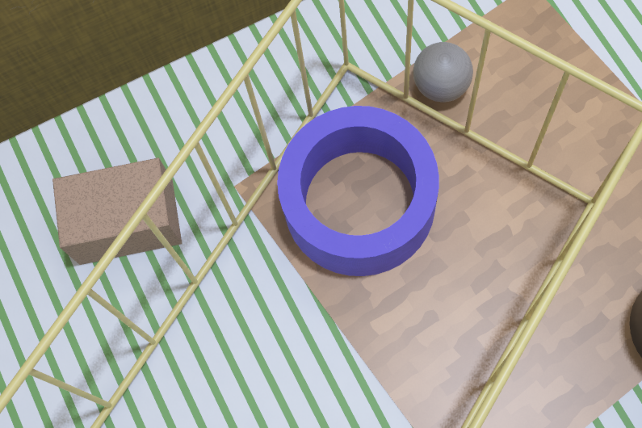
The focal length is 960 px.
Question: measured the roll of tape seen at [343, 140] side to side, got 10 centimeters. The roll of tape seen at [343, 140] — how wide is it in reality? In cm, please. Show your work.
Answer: Physical span ≈ 10.0 cm (as stated)
No estimate is needed, so the answer is 10.0 cm.
